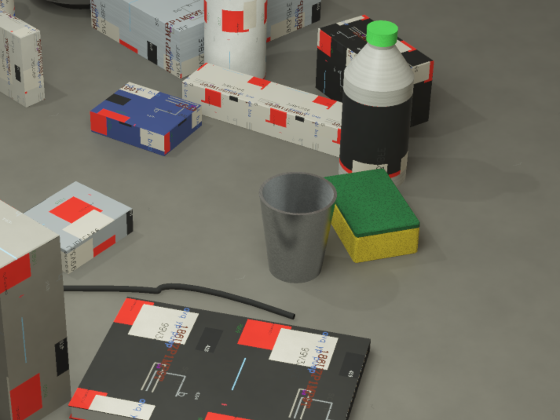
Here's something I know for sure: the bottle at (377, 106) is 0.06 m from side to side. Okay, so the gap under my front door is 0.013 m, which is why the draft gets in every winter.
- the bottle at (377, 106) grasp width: 0.06 m
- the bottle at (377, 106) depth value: 1.33 m
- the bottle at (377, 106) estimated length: 0.13 m
